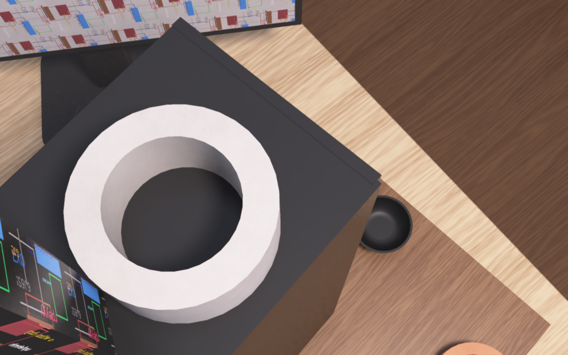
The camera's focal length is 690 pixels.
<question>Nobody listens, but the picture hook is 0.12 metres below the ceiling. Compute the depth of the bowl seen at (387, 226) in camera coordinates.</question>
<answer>Approximately 0.926 metres</answer>
